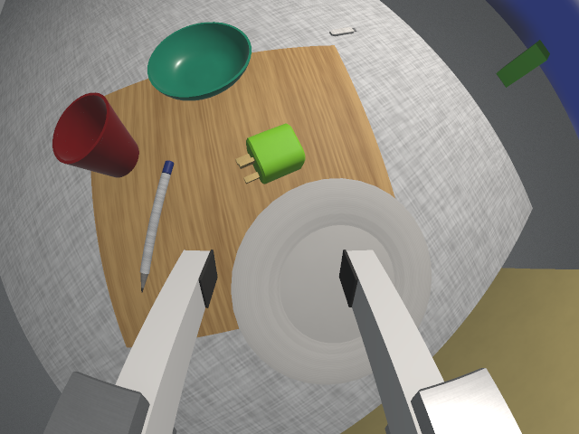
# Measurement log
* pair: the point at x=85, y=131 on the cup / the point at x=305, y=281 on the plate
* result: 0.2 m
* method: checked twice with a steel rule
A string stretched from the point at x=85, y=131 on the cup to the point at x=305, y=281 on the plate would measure 0.2 m.
